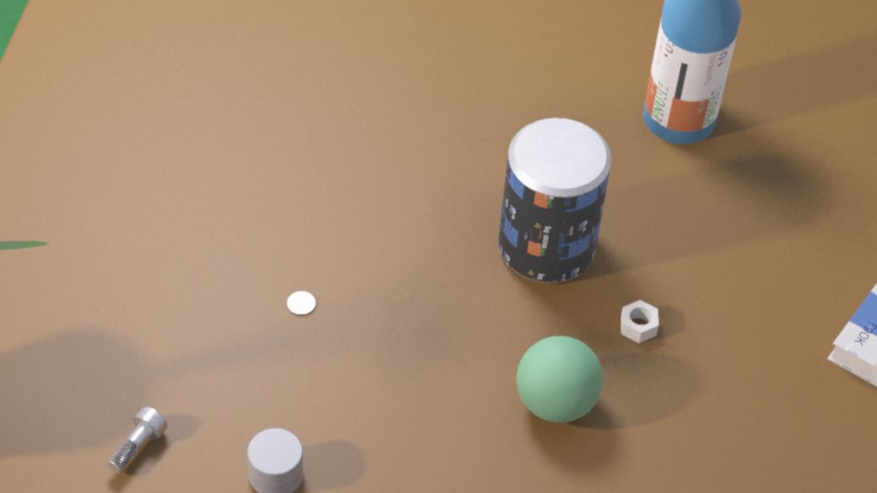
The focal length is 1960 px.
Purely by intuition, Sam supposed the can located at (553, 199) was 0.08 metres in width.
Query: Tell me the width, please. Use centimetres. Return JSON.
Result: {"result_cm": 7}
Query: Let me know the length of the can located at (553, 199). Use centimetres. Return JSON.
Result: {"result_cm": 12}
